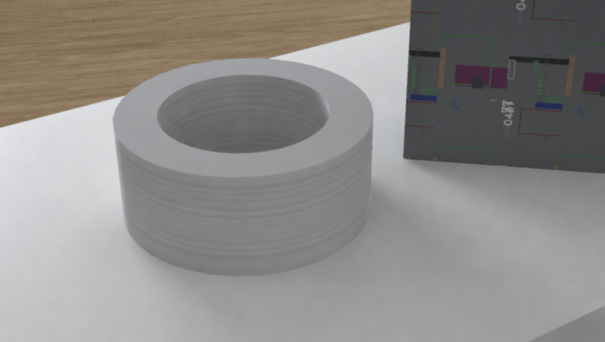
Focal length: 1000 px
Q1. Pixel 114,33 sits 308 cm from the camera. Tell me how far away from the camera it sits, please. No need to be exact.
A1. 308 cm from the camera.

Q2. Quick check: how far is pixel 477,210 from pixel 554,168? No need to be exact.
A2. It comes to 5 cm.

